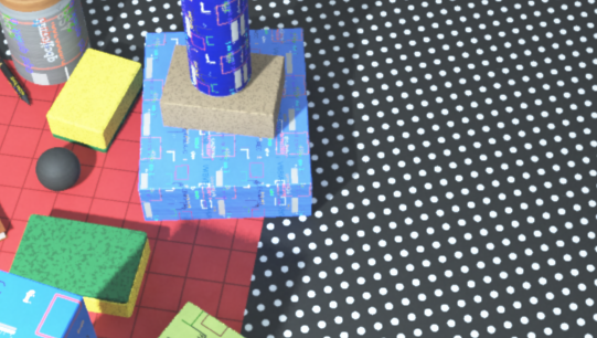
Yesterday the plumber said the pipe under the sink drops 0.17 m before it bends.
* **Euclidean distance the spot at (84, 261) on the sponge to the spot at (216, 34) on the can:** 0.22 m
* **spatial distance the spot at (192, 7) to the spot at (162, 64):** 0.166 m
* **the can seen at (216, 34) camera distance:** 0.881 m
